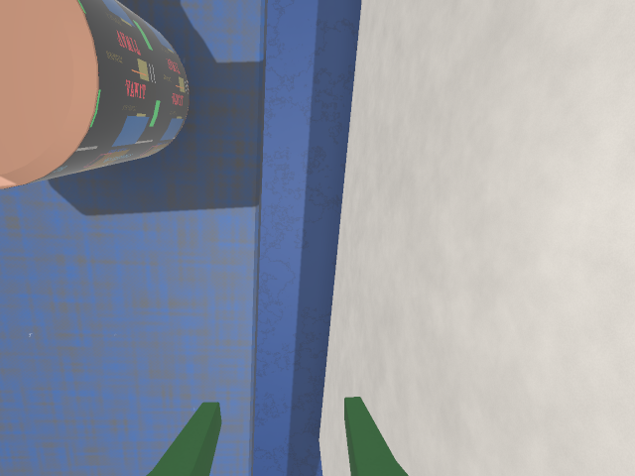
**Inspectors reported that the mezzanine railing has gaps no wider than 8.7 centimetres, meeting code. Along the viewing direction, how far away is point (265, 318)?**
Approximately 104.9 centimetres.

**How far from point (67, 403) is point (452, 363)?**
Approximately 30.4 centimetres.

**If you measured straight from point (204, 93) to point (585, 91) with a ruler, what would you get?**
Approximately 20.7 centimetres.

